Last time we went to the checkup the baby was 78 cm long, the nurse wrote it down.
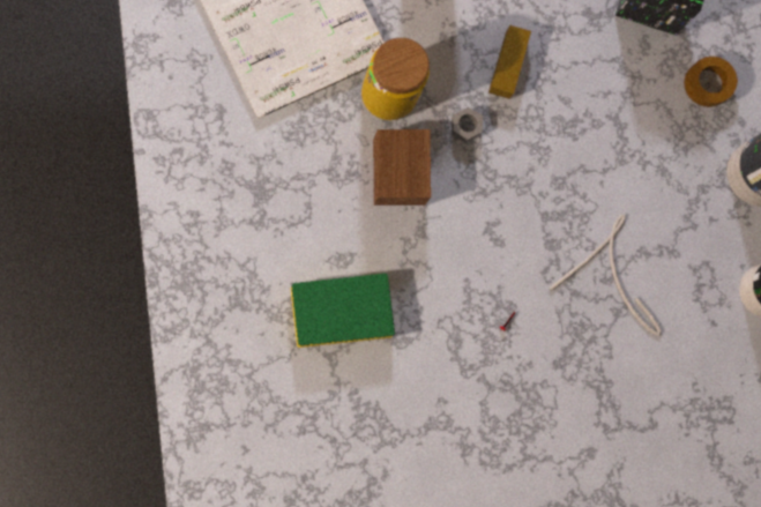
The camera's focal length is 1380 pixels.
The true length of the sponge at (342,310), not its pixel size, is 11 cm.
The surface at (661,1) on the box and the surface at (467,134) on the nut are 25 cm apart.
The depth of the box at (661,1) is 150 cm.
